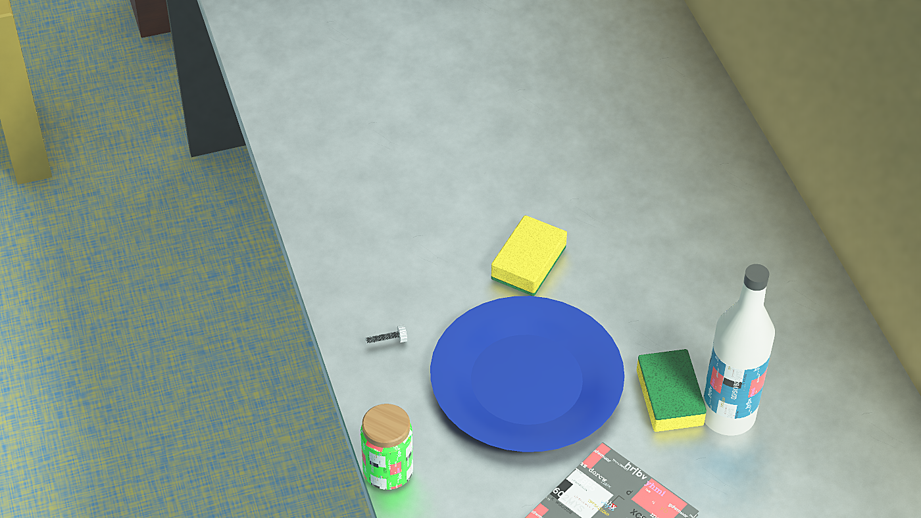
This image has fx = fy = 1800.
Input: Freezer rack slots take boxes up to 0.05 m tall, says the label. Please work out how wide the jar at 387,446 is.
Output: 0.07 m
